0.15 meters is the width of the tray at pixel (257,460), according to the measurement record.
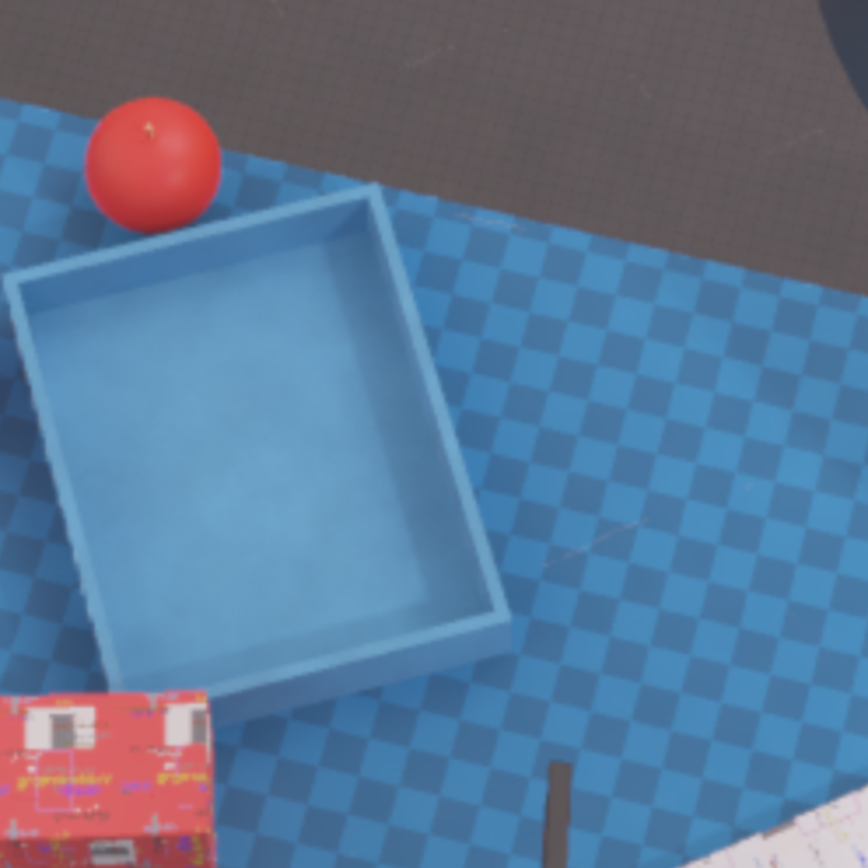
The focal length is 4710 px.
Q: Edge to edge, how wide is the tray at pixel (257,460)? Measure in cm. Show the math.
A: Real size = 15.0 cm (given)
No estimate is needed, so the answer is 15.0 cm.
